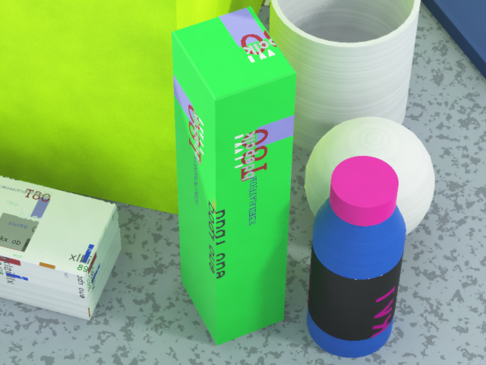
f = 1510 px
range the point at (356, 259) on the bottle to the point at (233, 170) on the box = 7.6 centimetres
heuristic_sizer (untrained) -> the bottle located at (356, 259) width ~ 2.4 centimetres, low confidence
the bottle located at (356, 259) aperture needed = 4.2 centimetres
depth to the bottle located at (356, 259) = 67.8 centimetres
